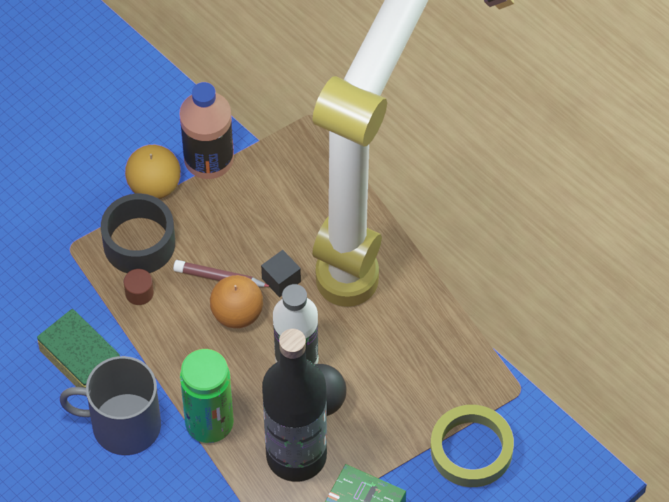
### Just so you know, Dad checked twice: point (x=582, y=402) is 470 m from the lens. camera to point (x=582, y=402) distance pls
That 470 m doesn't fit this picture. I'd estimate 470 centimeters.

